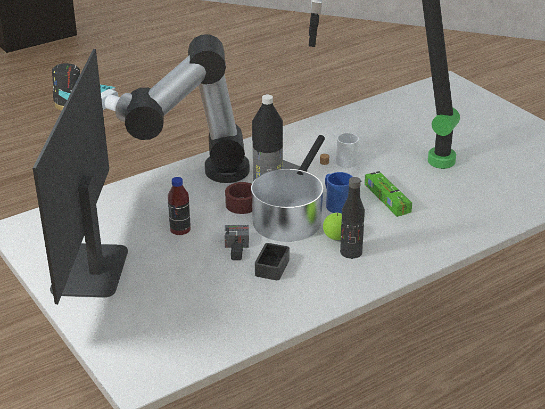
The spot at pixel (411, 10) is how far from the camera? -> 5.99 m
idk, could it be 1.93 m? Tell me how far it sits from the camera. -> 5.99 m
